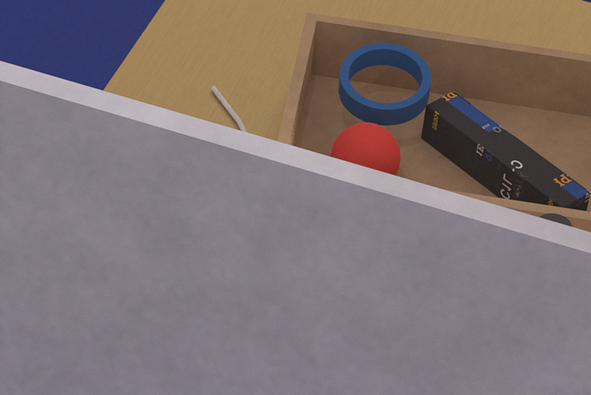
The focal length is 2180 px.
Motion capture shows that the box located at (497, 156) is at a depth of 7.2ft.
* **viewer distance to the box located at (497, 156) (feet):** 7.2
